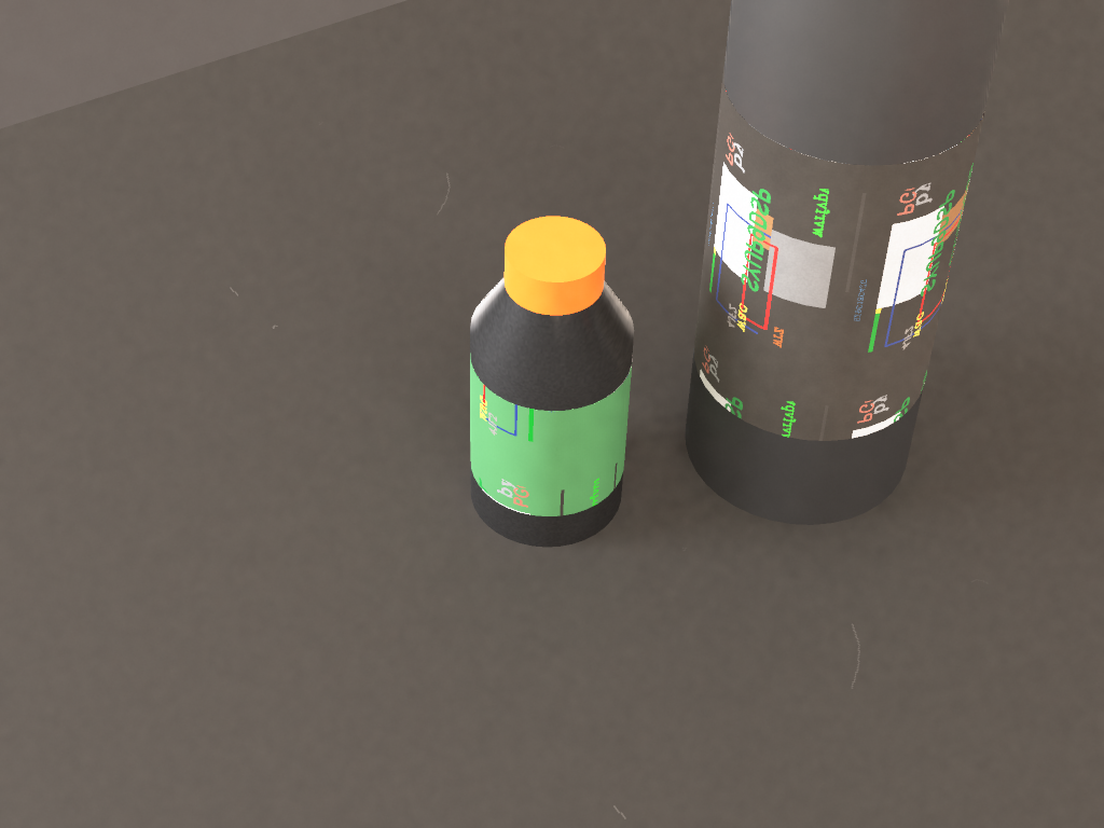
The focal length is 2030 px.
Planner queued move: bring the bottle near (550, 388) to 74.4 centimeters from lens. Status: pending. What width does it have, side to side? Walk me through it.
Distance from the camera ≈ 62.5 cm
Opposite edges: (470, 381), (630, 381)
Apparent span = 630 − 470 = 160 px
Actual span = distance from the camera × apparent span / focal length = 62.5 × 160 / 2030 = 4.9 cm
